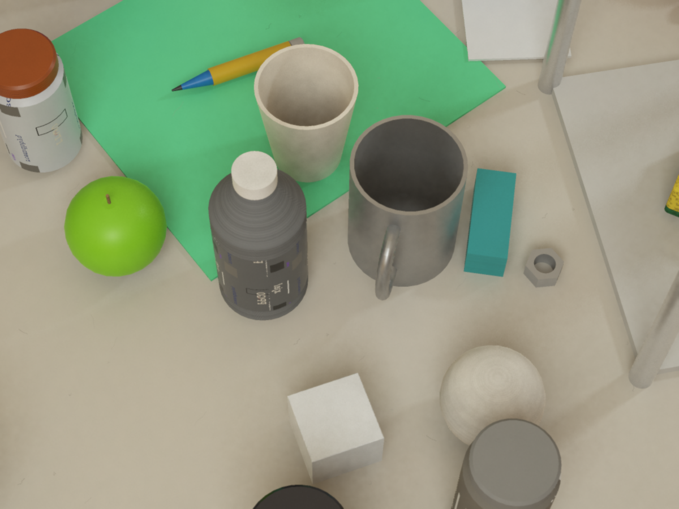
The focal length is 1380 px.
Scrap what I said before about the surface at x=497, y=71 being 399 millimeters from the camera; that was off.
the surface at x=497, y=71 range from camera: 1140 millimeters
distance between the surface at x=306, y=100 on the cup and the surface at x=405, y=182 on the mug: 102 millimeters
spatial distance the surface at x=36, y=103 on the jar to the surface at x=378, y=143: 252 millimeters
